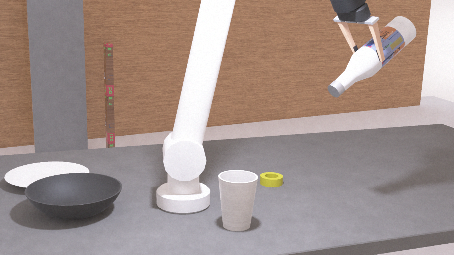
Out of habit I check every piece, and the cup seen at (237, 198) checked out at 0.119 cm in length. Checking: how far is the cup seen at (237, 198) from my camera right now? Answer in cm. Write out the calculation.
0.119 cm can't be right, so I'll go by the picture.
True size ≈ 11.9 cm
Opposite edges: (237, 170), (237, 231)
Apparent size = 231 - 170 = 61 px
Focal length ≈ 600 px
Distance from the camera = focal length * true size / apparent size = 600 * 11.9 / 61 = 117.0 cm
